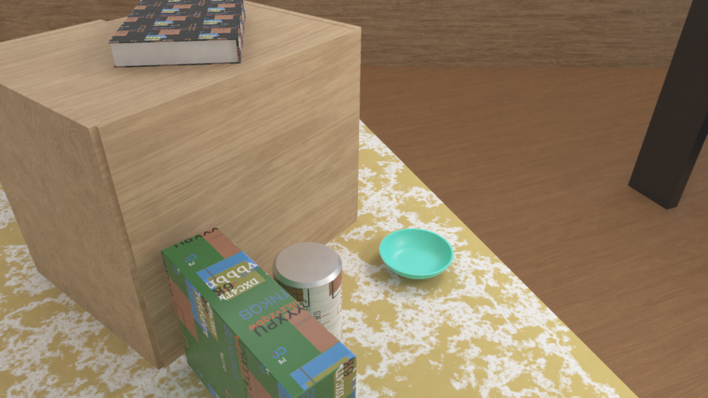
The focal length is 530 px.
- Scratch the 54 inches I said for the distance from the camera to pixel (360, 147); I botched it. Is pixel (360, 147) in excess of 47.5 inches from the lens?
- No.
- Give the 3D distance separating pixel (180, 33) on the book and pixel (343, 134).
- My estimate is 9.6 inches.
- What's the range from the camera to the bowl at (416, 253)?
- Close to 29.4 inches.
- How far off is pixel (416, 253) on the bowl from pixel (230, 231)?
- Just about 10.8 inches.
